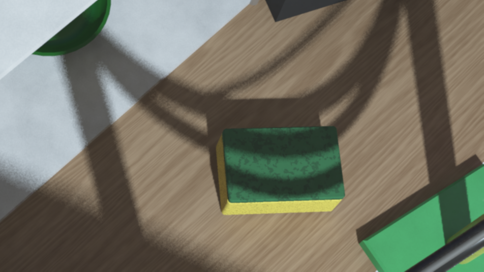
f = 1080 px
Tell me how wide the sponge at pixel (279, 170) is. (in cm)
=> About 6.6 cm.
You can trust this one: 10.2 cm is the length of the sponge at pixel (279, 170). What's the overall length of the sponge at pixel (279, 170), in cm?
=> 10.2 cm, as you mentioned.
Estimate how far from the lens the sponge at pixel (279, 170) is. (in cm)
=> The depth is 88.9 cm.
